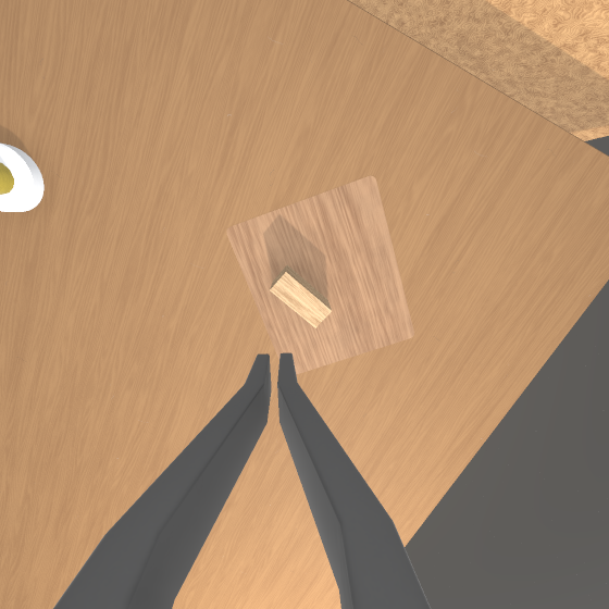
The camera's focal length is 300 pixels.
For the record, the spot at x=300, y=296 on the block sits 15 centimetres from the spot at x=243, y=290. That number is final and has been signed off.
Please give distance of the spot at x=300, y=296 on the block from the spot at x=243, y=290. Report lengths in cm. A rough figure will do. 15
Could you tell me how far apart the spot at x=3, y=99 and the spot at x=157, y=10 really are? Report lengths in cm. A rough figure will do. 33
